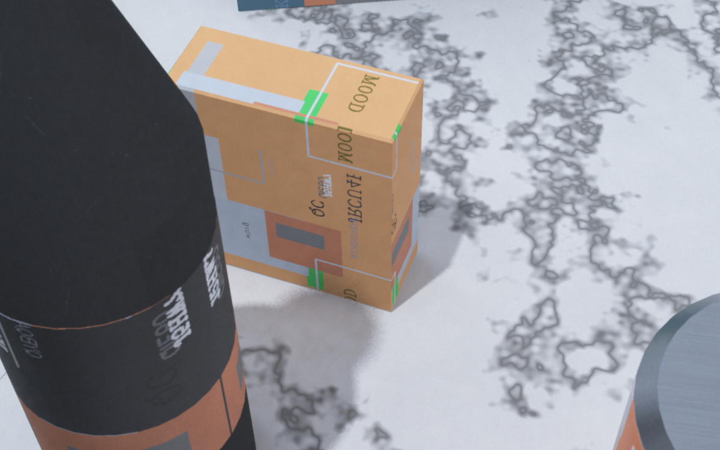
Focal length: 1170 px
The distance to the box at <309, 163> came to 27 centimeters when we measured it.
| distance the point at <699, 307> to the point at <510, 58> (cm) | 18.8 |
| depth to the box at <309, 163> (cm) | 27 |
